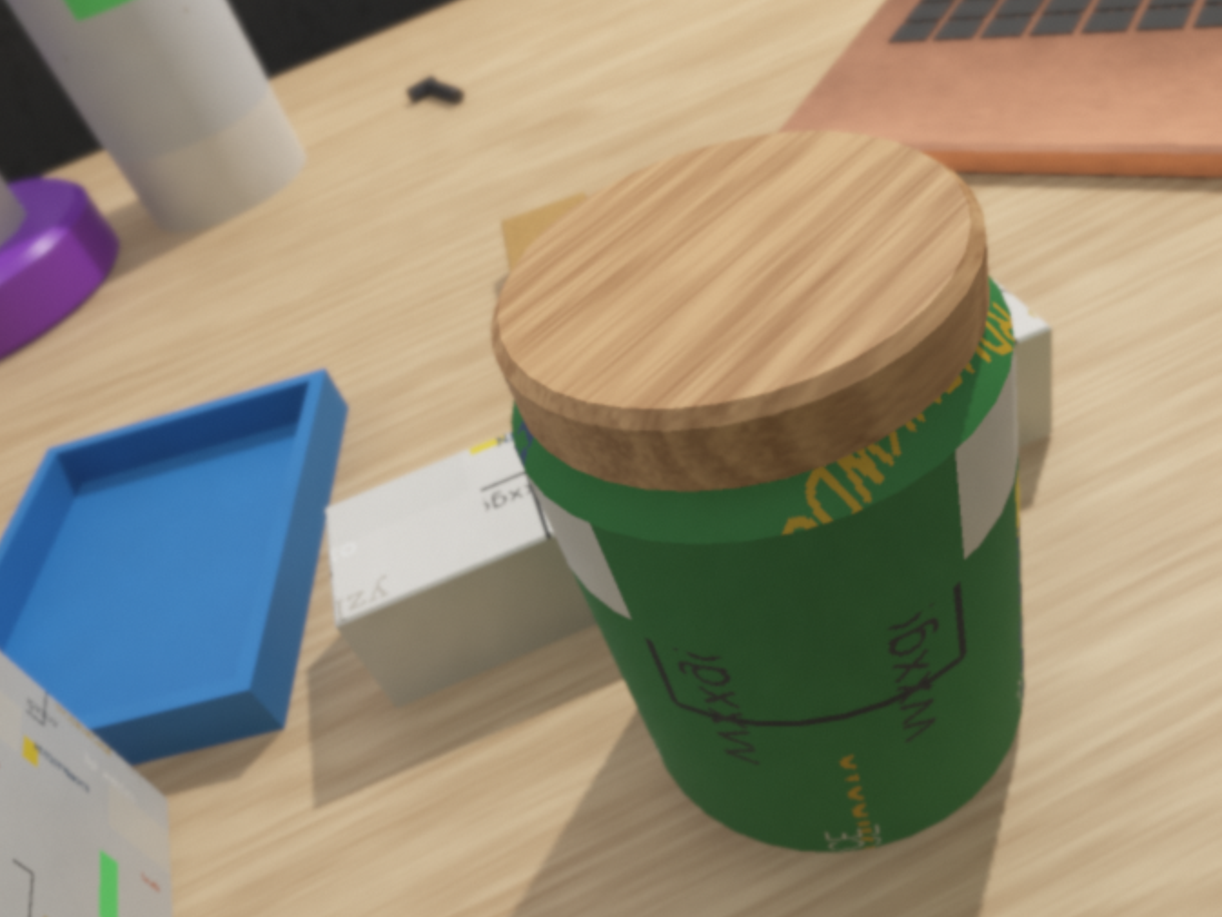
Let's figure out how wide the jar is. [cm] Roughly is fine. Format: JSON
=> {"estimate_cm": 7}
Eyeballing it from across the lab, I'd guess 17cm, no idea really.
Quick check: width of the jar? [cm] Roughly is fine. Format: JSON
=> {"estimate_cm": 7}
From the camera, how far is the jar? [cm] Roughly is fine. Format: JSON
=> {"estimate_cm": 13}
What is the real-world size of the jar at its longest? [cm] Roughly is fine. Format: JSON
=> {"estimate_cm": 13}
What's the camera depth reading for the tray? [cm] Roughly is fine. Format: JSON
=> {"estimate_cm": 32}
